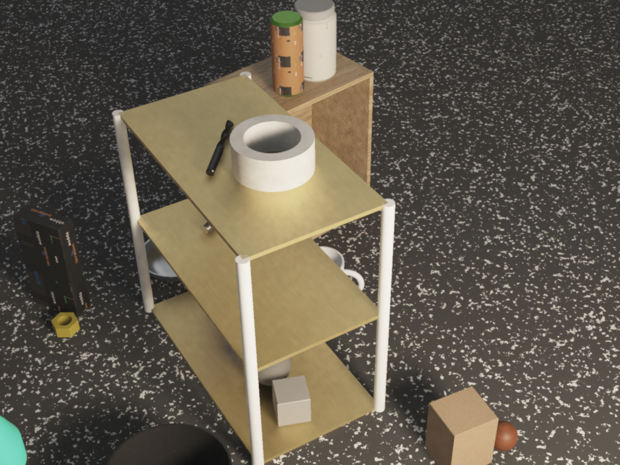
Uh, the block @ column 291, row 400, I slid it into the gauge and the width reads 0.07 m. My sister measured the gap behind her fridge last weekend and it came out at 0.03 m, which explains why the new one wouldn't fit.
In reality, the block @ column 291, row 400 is 0.07 m wide.
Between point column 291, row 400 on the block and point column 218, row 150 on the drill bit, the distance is 0.5 m.
